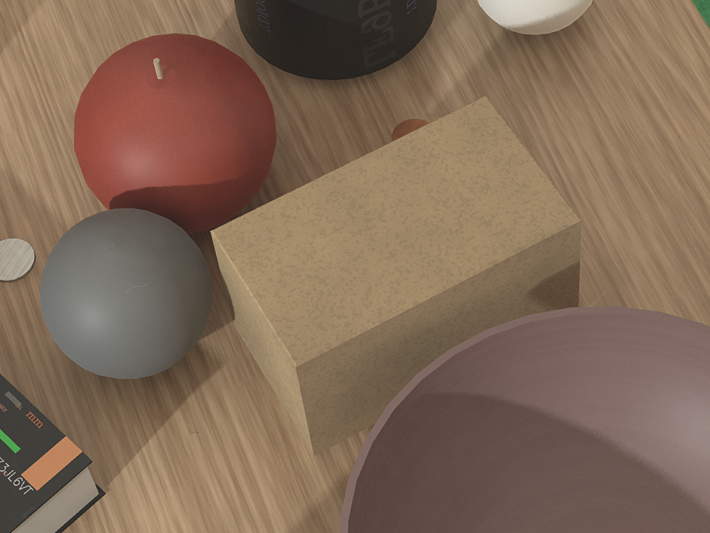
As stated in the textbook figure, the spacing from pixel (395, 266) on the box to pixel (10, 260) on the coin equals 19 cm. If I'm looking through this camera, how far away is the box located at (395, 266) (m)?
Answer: 0.734 metres
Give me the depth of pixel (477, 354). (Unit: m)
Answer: 0.73 metres
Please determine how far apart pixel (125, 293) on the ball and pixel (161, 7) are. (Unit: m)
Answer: 0.204 metres
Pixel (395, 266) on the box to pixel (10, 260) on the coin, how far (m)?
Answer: 0.19 metres
